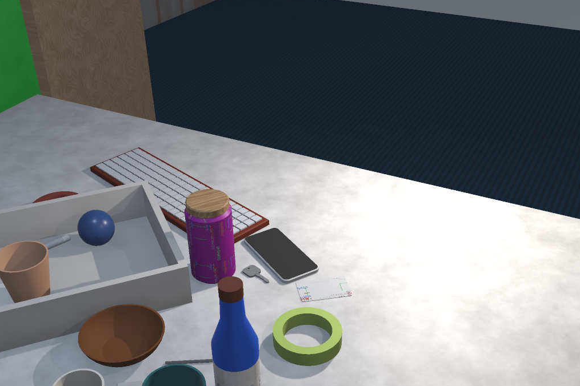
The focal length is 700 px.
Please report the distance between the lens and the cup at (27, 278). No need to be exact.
Roughly 111 cm
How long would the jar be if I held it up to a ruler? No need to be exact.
Roughly 16 cm
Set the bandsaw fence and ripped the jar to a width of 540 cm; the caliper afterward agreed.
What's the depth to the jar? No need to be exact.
Roughly 114 cm
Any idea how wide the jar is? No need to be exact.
540 cm can't be right. It looks like about 8 cm.
